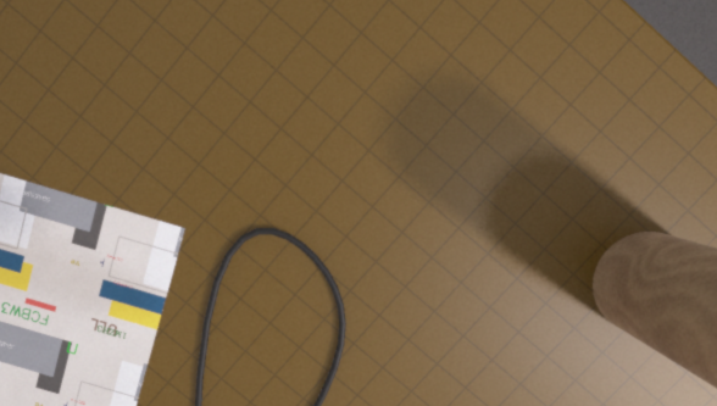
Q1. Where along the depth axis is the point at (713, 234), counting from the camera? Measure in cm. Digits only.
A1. 27.6

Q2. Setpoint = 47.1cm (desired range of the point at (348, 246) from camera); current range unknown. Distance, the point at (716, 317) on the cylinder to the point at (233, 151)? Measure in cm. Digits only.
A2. 18.9

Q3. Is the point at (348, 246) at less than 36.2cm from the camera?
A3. Yes

